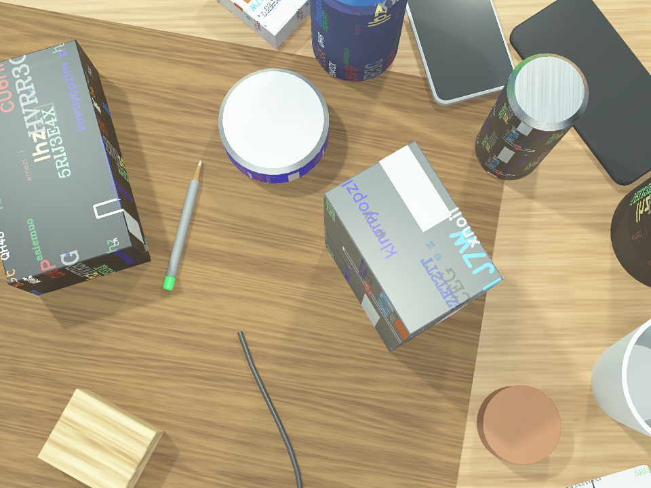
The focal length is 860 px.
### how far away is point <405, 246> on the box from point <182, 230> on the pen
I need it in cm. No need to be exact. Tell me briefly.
I get 23 cm.

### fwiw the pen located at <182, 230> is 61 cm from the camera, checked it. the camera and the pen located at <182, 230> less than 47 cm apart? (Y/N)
N.

